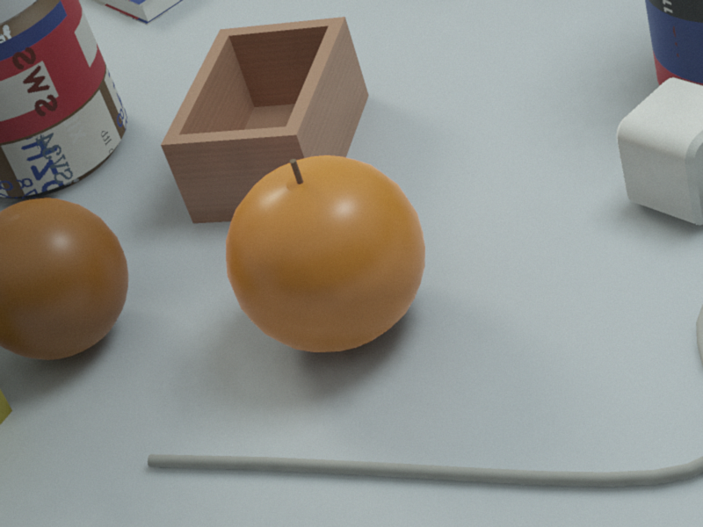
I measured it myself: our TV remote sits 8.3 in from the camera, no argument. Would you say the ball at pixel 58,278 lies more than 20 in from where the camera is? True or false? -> True.
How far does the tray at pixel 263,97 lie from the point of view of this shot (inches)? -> 29.4 in.
